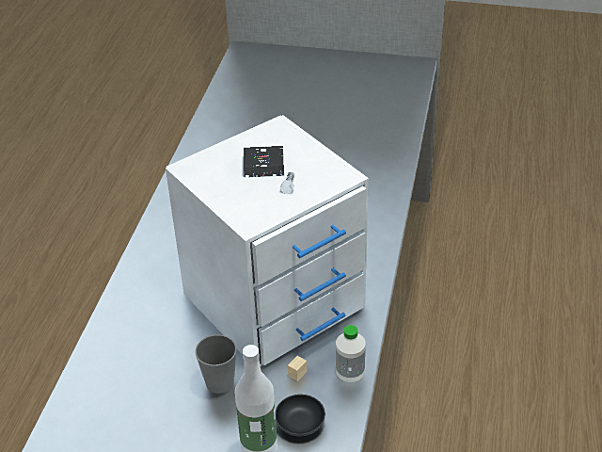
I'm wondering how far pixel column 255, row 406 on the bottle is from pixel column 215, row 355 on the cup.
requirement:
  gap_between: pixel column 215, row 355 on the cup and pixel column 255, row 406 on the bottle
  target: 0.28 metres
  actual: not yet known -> 0.3 metres
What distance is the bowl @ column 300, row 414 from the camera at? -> 2.07 metres
